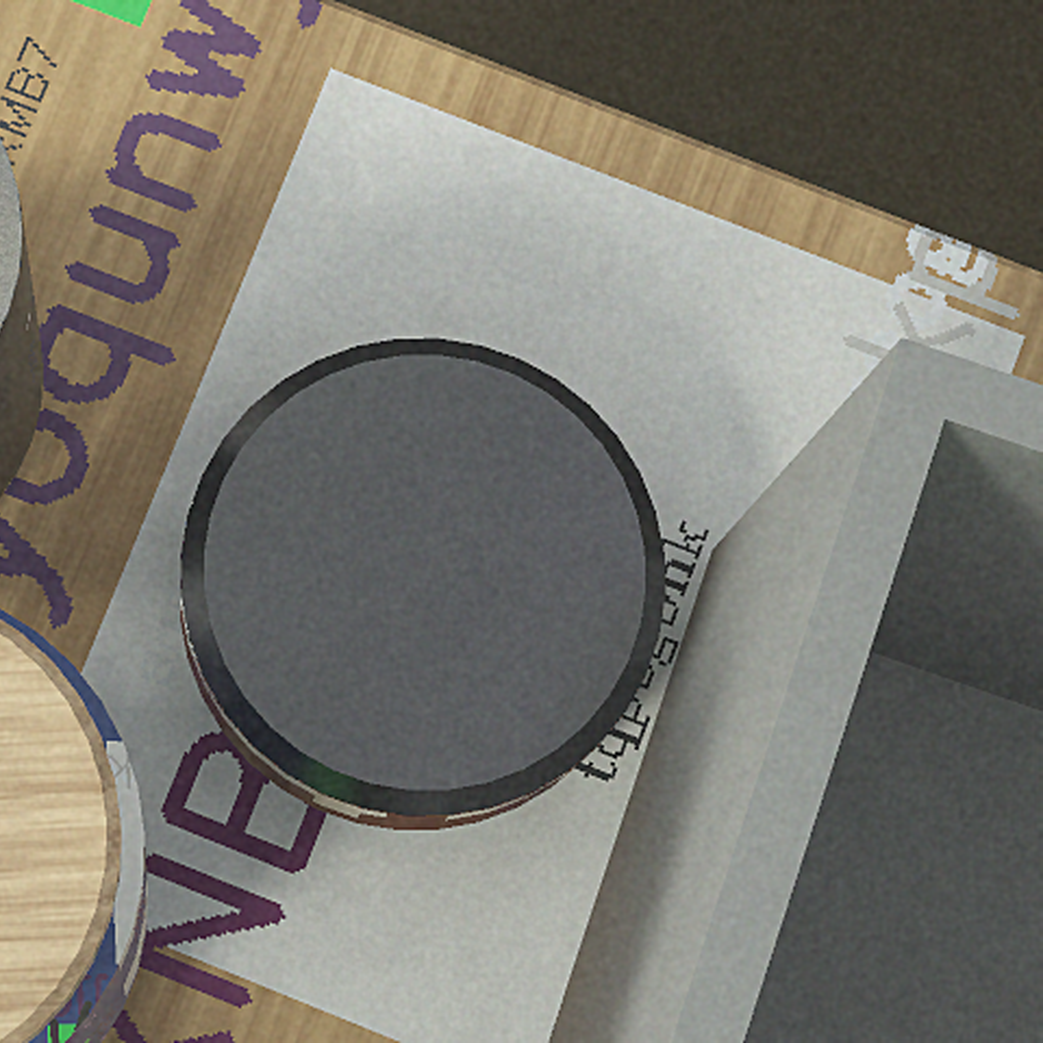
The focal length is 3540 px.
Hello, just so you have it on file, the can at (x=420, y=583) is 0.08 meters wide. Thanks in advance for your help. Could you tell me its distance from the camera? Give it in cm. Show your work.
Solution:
True size = 8.0 cm (your figure)
Edges: (181, 584), (663, 584)
Size in the image = 663 - 181 = 482 px
Depth = focal length * true size / size in the image = 3540 * 8.0 / 482 = 58.8 cm
